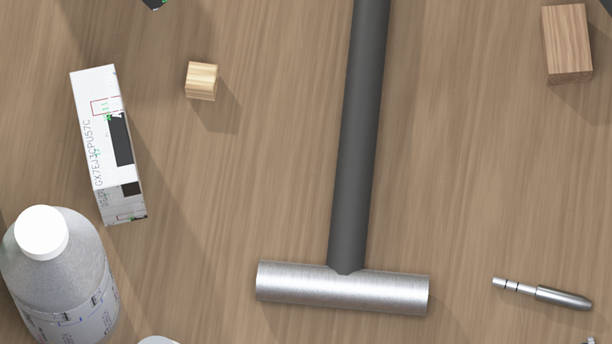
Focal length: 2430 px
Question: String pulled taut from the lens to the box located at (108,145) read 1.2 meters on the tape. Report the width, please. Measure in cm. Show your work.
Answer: Distance: about 120.0 cm (given)
Opposite edges: (85, 150), (131, 140)
Apparent size = sqrt((131 - 85)^2 + (150 - 140)^2) = 47 px
Physical size = distance * apparent size / focal length = 120.0 * 47 / 2430 = 2.3 cm
